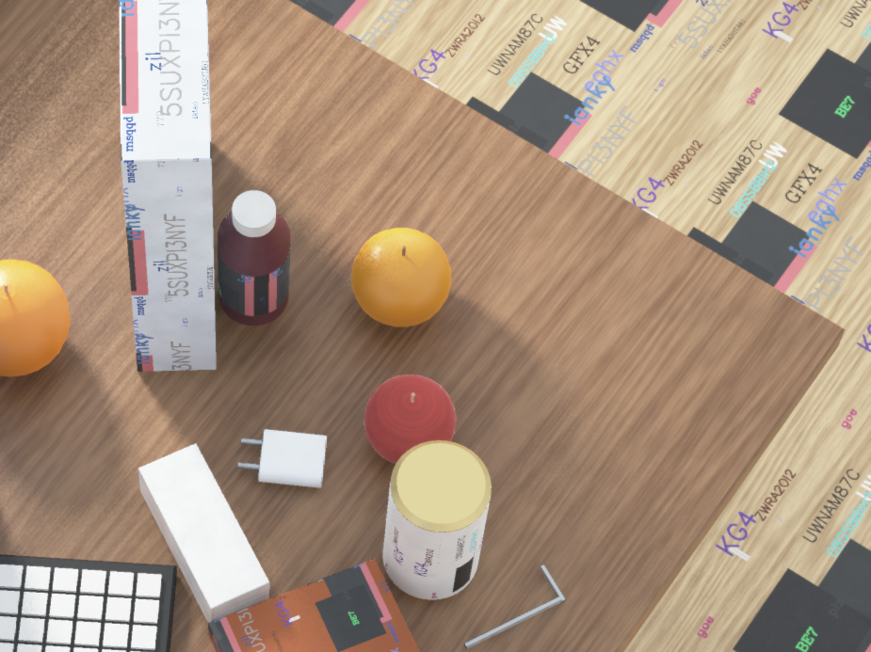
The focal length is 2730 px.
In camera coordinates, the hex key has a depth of 1.9 meters.
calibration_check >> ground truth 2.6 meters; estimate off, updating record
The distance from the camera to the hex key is 2.6 meters.
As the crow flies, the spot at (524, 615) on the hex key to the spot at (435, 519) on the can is 0.2 meters.
